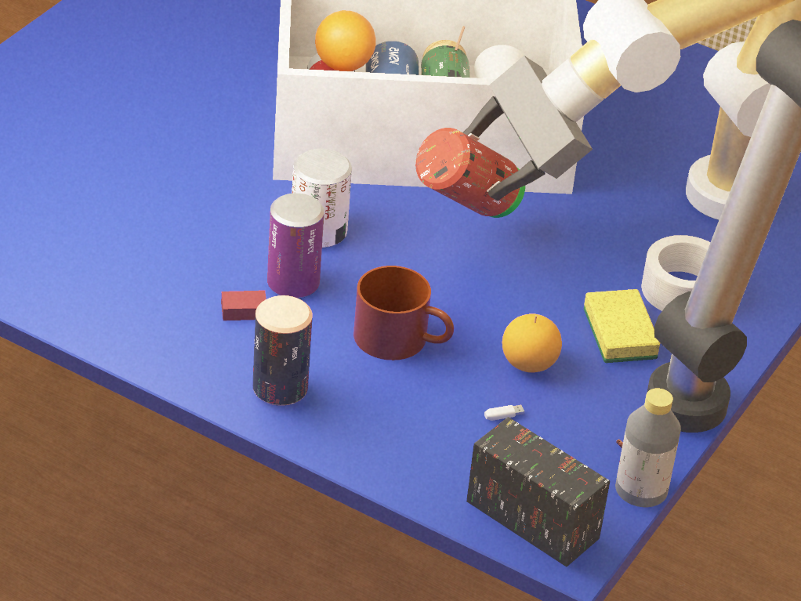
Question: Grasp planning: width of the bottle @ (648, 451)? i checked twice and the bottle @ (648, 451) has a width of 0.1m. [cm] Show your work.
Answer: True size = 10.0 cm (from the question)
Answer: 10.0 cm
